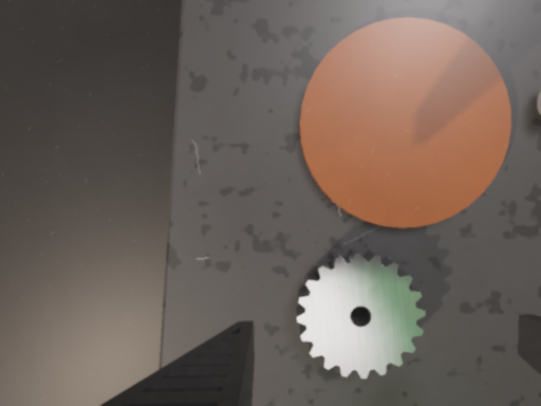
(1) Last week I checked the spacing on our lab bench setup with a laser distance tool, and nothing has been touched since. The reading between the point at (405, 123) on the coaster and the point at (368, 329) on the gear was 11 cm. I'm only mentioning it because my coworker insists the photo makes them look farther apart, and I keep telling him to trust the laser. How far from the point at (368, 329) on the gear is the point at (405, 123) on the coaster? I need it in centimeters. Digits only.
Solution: 11
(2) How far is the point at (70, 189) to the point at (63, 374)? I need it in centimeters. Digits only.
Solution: 47.9
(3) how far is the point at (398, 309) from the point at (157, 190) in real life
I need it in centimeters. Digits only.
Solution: 81.8
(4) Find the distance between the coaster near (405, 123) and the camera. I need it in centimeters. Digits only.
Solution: 19.7
